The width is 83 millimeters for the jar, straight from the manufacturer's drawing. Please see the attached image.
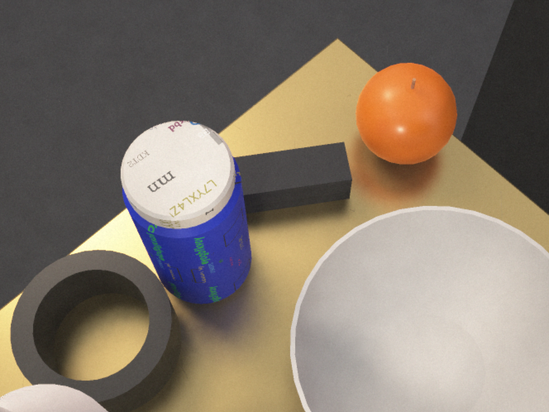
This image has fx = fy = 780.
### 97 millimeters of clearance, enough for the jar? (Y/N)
Y.

